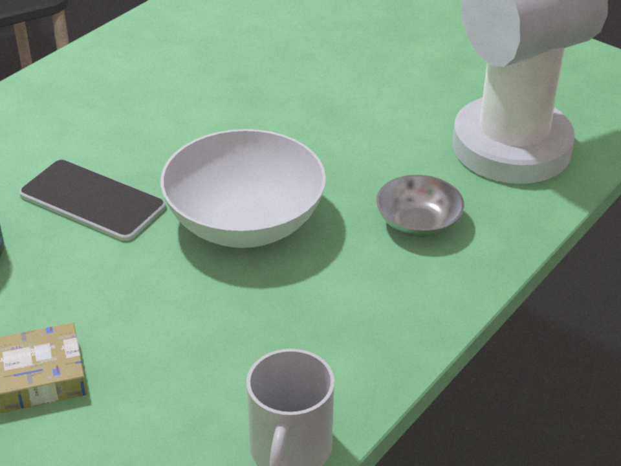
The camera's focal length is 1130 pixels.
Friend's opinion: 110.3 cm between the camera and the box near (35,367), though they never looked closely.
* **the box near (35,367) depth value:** 104.9 cm
